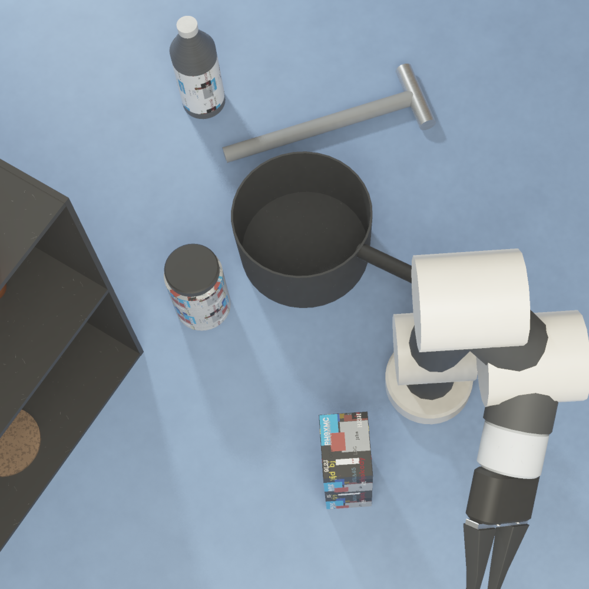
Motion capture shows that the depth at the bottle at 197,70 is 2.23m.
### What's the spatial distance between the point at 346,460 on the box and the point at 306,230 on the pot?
About 0.57m

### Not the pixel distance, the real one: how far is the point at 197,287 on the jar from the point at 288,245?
About 0.28m

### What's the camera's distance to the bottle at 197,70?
2.23m

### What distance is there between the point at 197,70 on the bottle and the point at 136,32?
About 0.32m

